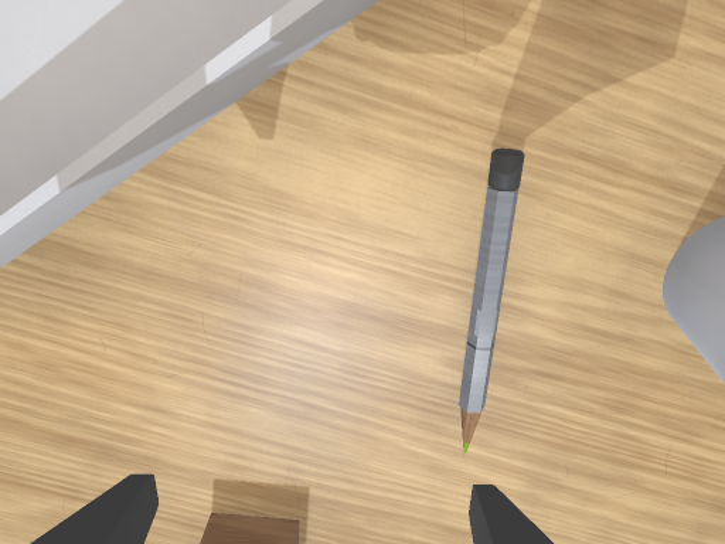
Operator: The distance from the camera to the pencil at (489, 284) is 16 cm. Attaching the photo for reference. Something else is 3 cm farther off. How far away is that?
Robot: 19 cm
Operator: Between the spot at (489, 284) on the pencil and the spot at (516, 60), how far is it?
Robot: 6.6 cm
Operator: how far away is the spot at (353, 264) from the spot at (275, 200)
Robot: 3.3 cm
